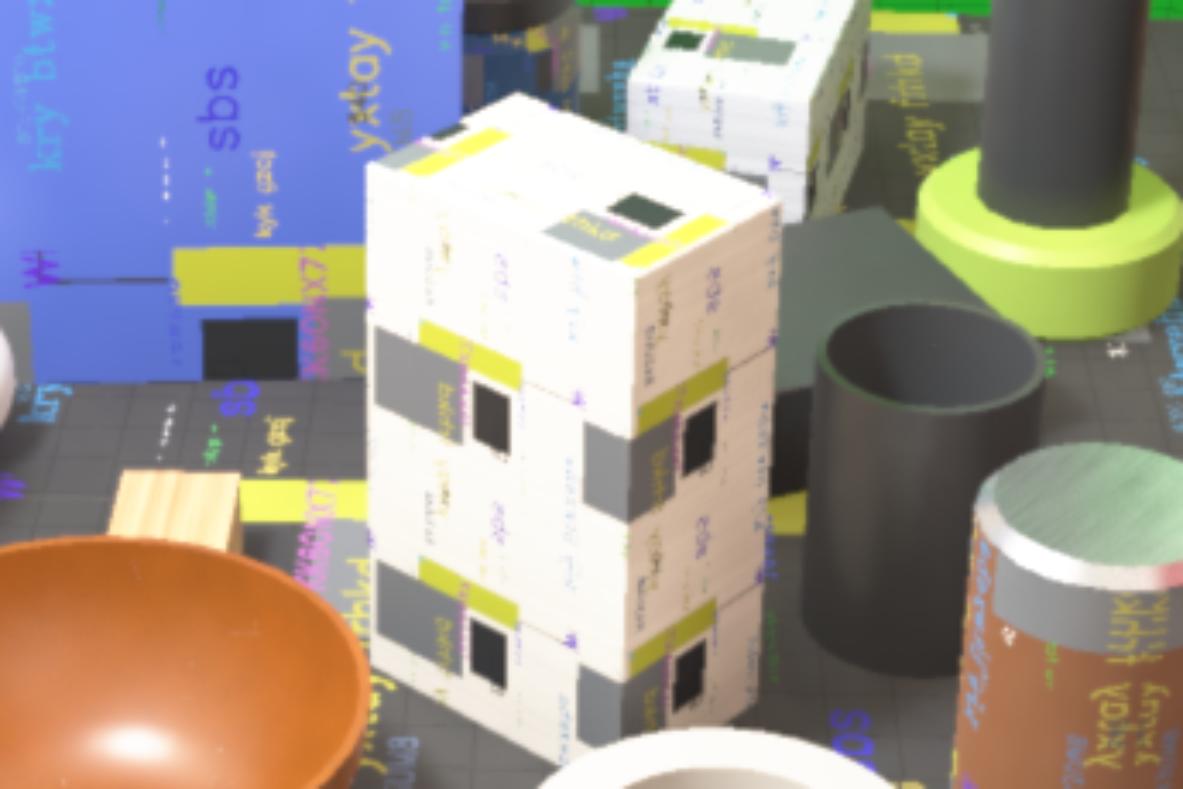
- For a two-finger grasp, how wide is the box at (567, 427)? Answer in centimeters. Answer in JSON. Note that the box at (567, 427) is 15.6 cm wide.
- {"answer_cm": 15.6}
